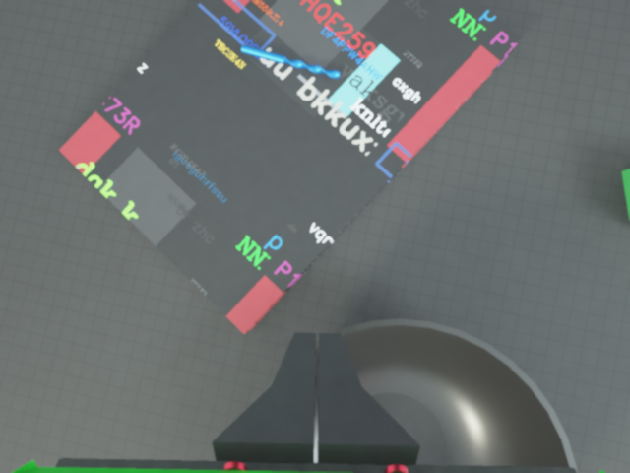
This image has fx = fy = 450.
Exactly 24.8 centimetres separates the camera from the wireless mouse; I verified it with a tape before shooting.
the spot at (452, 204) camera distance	28.4 centimetres
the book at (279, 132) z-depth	28 centimetres
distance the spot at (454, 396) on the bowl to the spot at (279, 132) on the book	18.9 centimetres
